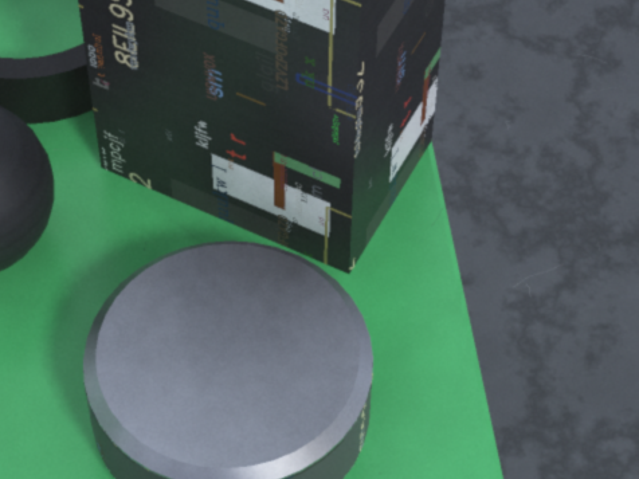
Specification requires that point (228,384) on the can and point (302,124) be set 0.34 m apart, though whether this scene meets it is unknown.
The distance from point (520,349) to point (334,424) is 0.858 m.
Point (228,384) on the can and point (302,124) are 0.08 m apart.
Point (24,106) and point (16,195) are 0.071 m apart.
